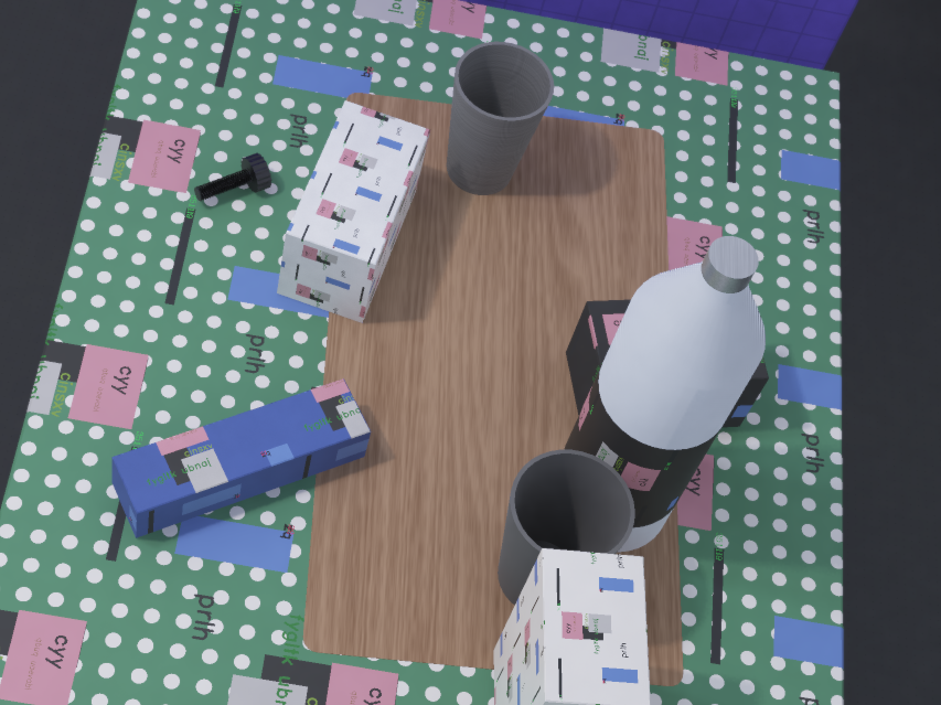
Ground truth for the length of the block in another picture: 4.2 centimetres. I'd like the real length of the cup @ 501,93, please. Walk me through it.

Depth ≈ 142.6 cm
Opposite edges: (493, 194), (507, 43)
Apparent size = sqrt((507 - 493)^2 + (194 - 43)^2) = 152 px
Focal length ≈ 1840 px
Actual size = depth * apparent size / focal length = 142.6 * 152 / 1840 = 11.8 cm
